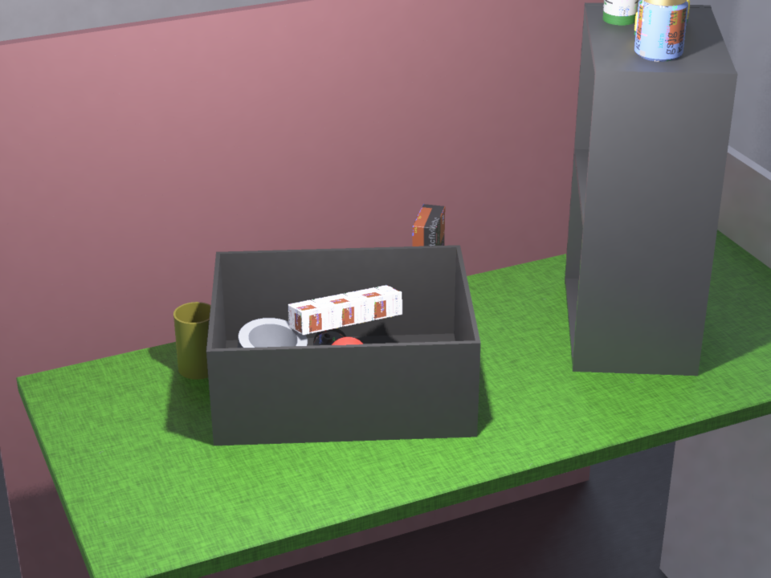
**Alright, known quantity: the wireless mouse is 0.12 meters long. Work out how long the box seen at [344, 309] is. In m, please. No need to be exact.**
Roughly 0.2 meters.

